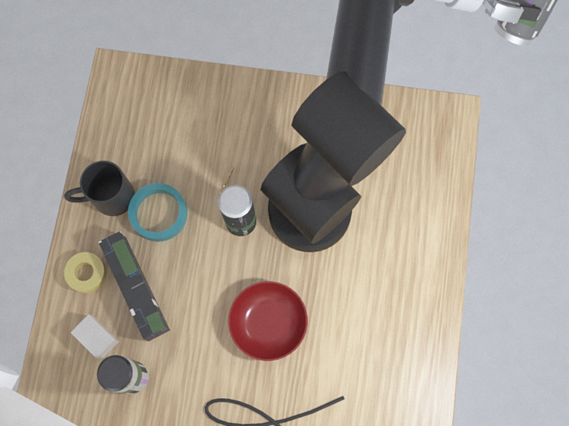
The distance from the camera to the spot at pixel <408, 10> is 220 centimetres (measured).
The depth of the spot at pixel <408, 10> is 220 centimetres.
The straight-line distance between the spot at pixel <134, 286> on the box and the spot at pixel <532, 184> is 131.9 centimetres.
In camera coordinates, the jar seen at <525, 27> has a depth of 114.4 centimetres.
